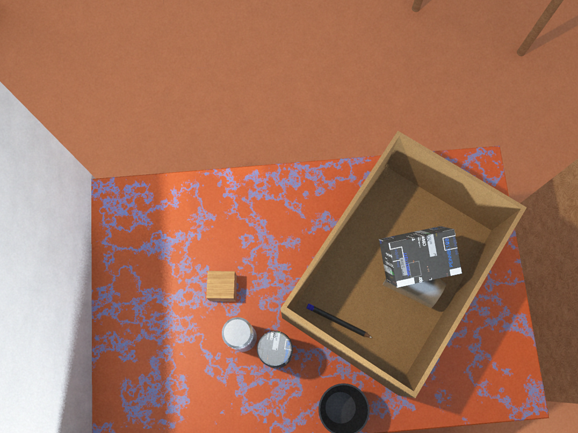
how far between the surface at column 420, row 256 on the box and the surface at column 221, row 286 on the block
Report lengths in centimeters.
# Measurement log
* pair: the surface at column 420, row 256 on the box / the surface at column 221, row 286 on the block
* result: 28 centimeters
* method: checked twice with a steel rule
Straight line: 28 centimeters.
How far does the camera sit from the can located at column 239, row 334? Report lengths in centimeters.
81.6 centimeters.
